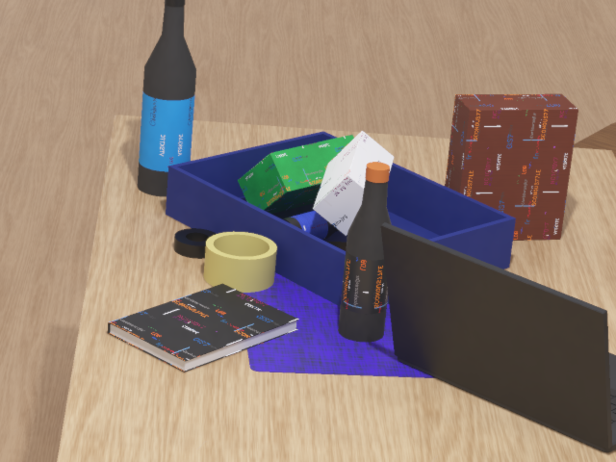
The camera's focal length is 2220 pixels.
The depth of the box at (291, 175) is 315 cm.
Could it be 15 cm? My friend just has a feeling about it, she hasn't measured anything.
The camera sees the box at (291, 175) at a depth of 315 cm.
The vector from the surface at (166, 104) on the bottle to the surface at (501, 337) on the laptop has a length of 78 cm.
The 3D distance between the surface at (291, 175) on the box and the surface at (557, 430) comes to 67 cm.
